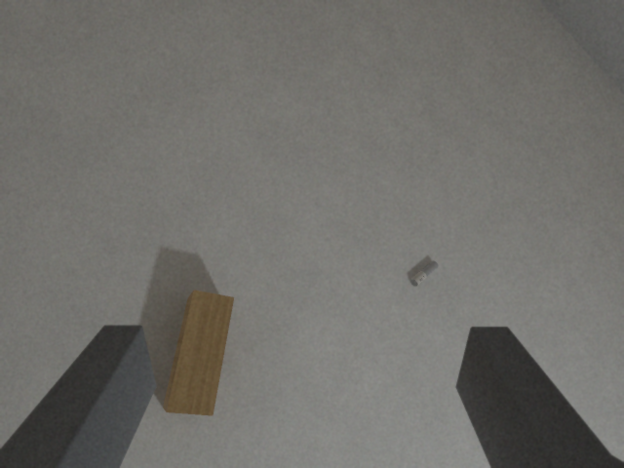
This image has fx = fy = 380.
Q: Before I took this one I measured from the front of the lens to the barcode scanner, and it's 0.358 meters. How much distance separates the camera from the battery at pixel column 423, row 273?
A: 0.453 meters
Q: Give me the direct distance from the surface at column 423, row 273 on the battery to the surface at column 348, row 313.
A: 0.112 meters
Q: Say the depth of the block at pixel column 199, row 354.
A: 0.295 meters
